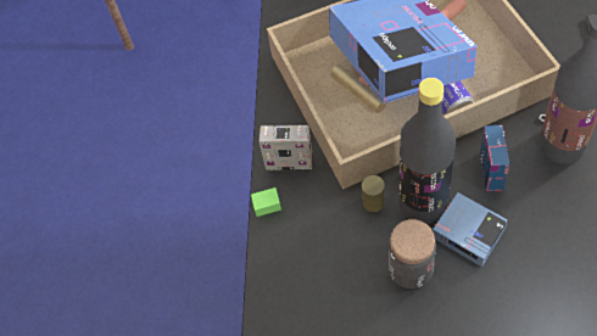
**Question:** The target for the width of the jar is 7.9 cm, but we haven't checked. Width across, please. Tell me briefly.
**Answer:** That'd be about 6.1 cm.

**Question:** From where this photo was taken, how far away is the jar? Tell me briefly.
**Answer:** Around 103.2 cm.

